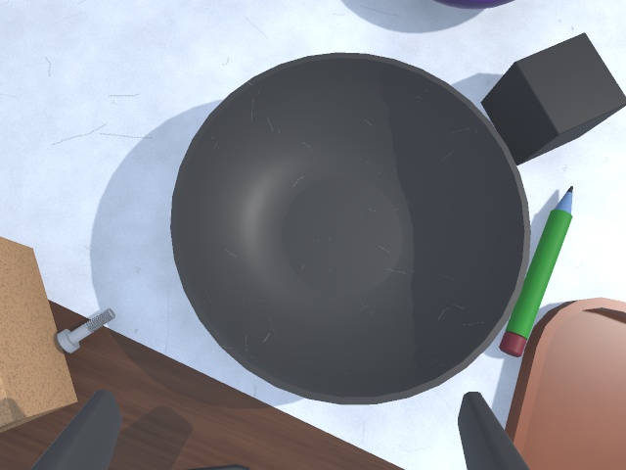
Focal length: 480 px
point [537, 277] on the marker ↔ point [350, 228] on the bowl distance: 10 centimetres
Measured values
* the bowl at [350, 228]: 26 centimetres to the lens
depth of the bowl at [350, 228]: 26 centimetres
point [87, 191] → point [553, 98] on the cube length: 25 centimetres
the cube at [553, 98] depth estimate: 24 centimetres
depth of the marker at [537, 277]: 25 centimetres
